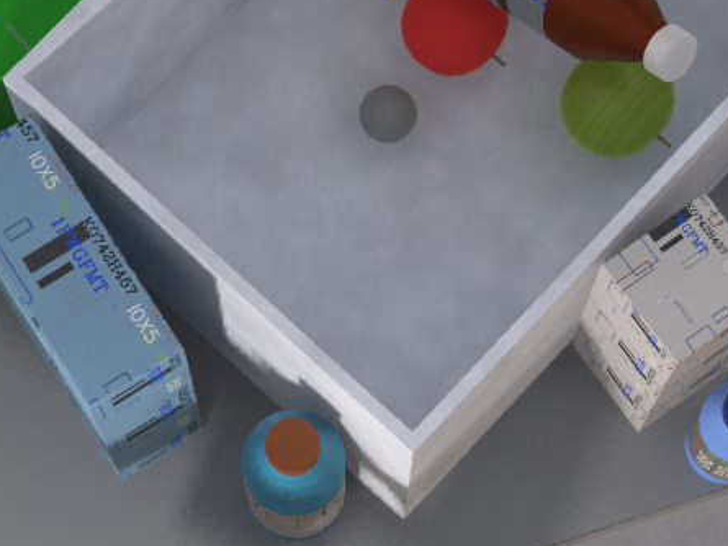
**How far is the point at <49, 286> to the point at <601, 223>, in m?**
0.39 m

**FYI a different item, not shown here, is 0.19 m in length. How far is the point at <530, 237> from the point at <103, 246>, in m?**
0.33 m

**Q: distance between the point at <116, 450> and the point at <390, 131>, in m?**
0.27 m

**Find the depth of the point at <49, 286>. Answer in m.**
1.44 m

